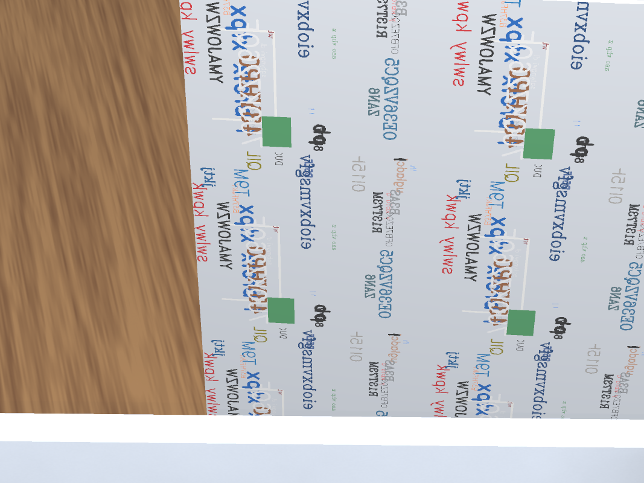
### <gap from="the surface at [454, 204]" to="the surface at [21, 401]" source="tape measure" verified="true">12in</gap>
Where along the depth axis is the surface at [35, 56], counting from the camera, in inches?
43in.

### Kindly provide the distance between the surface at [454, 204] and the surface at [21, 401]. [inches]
12in.

